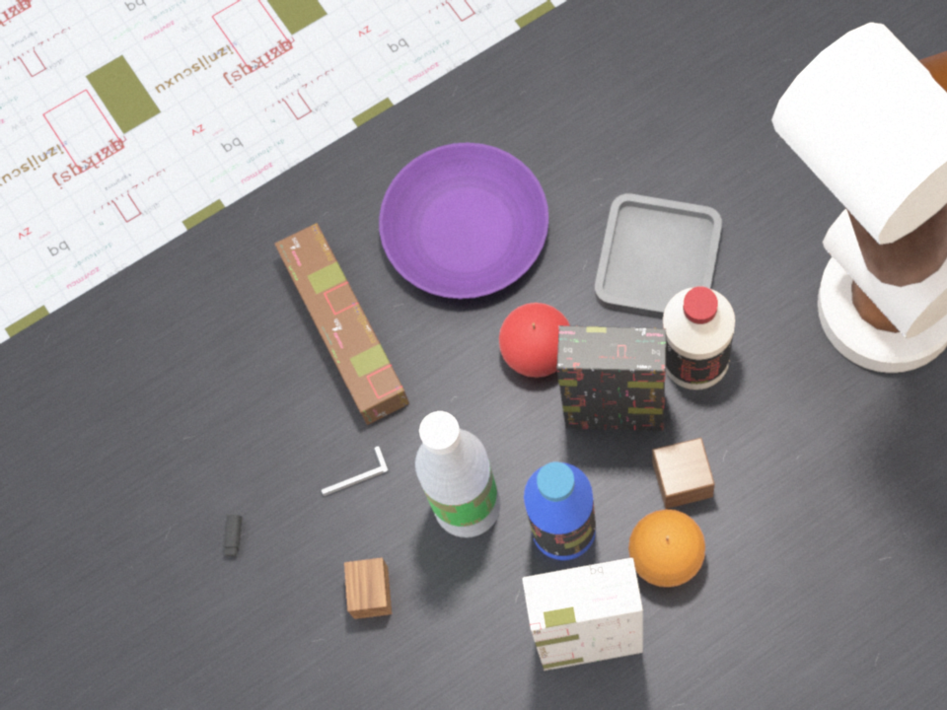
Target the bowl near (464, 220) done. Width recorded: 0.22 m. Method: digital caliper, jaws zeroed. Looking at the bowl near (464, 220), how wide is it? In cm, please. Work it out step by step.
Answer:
Actual size ≈ 22.0 cm (your figure)
Answer: 22.0 cm
